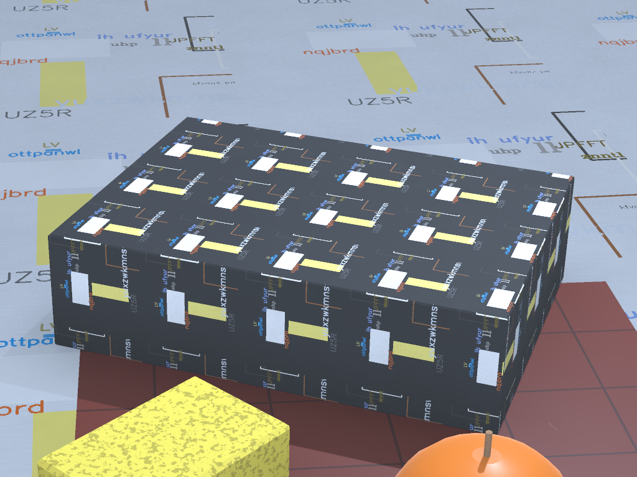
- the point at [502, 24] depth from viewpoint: 120.1 cm
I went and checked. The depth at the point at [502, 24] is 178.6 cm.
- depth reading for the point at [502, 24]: 178.6 cm
